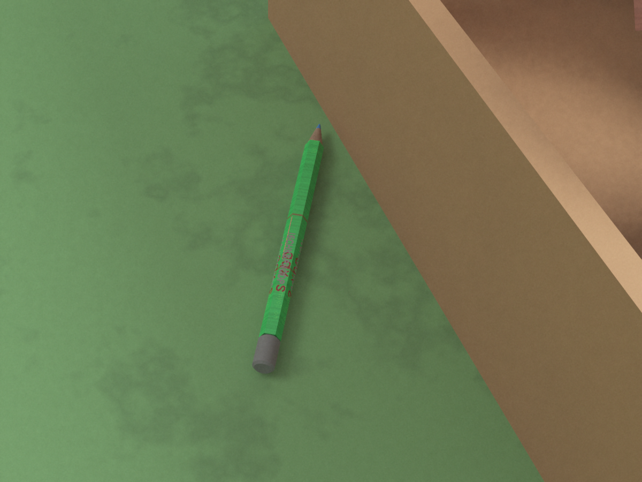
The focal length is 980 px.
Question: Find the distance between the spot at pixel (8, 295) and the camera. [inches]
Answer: Around 16.9 in.

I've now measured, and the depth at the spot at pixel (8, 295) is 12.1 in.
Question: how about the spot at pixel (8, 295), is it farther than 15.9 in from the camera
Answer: Nope.

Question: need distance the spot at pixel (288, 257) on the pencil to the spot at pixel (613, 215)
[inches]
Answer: Around 4.5 in.

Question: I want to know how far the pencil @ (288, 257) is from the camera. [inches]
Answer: Around 12.3 in.

